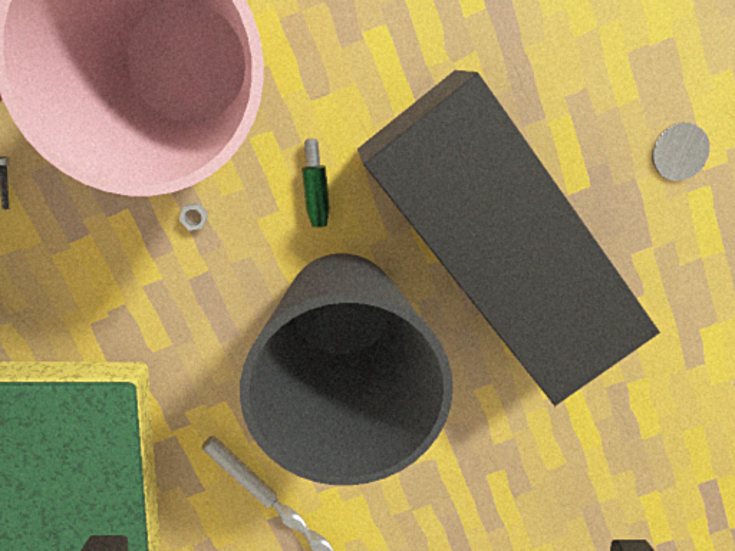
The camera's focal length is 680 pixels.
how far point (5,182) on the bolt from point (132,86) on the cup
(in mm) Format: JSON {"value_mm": 64}
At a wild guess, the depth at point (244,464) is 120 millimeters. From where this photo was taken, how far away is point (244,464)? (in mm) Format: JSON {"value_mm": 308}
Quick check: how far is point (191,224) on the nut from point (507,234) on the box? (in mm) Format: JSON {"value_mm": 124}
